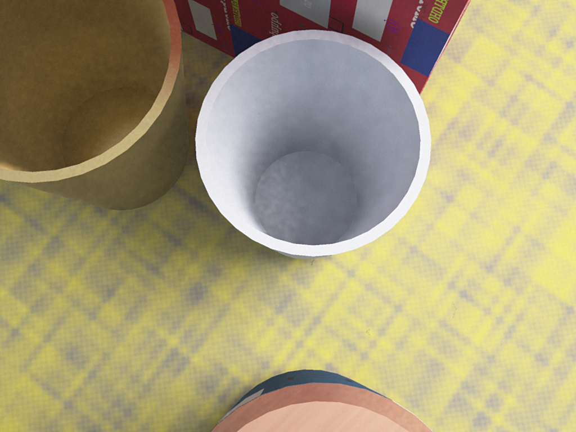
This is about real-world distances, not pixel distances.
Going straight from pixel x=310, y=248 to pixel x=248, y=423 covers 52 mm.
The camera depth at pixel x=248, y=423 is 160 mm.
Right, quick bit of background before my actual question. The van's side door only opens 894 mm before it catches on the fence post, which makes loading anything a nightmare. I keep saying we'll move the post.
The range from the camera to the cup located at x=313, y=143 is 274 mm.
